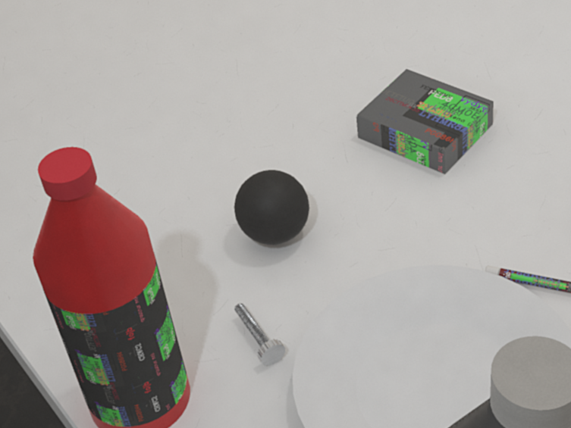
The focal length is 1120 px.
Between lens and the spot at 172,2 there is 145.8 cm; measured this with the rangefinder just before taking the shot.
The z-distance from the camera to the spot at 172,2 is 145.8 cm.
